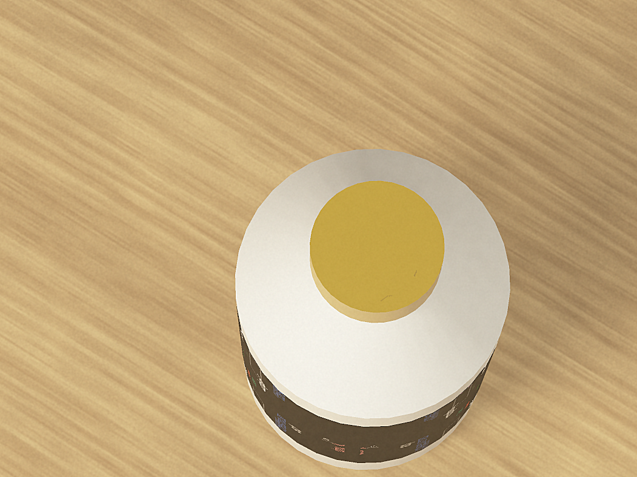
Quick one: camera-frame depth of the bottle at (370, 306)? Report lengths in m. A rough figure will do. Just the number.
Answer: 0.63
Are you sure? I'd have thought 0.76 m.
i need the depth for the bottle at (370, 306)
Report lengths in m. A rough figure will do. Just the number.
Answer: 0.63
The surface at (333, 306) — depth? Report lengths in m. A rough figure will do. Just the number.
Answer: 0.64
